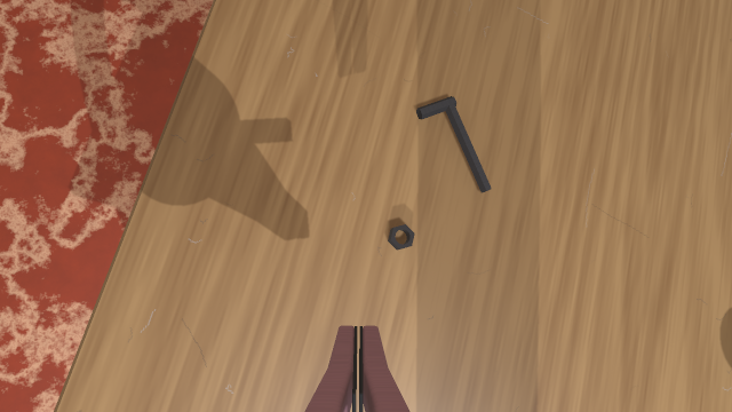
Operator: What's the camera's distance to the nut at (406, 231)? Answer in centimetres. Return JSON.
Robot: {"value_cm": 24.5}
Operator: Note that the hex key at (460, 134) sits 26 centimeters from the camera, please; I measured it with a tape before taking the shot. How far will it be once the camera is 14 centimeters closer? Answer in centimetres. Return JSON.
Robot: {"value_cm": 12}
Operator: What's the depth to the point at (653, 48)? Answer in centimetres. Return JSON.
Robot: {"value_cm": 30.8}
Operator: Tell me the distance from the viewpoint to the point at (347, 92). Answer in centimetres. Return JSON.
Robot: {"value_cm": 25.6}
